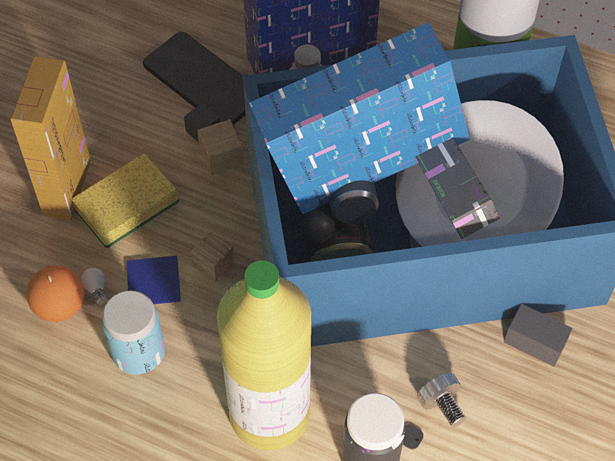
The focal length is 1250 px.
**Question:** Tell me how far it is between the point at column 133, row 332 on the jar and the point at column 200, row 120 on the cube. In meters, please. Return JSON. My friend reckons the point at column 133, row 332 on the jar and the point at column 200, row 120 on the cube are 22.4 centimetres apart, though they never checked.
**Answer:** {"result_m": 0.331}

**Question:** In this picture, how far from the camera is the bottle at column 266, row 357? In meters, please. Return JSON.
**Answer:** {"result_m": 1.141}

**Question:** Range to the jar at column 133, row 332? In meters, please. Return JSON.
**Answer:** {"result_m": 1.305}

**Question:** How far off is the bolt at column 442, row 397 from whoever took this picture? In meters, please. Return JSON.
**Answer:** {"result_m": 1.338}

